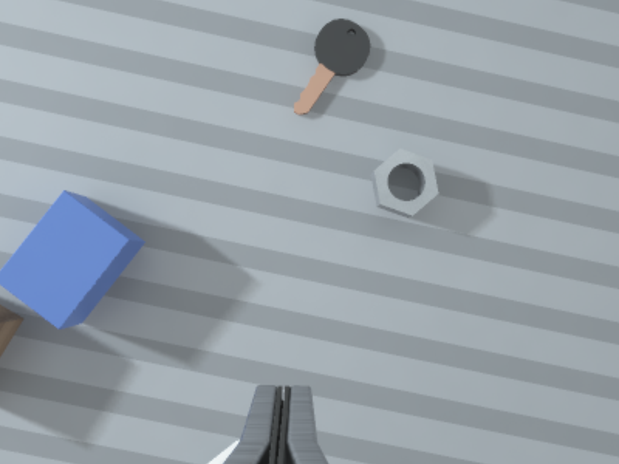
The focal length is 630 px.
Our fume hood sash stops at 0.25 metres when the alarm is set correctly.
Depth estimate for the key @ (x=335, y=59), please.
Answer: Approximately 0.284 metres.
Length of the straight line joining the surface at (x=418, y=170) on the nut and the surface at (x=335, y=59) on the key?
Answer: Approximately 0.062 metres.
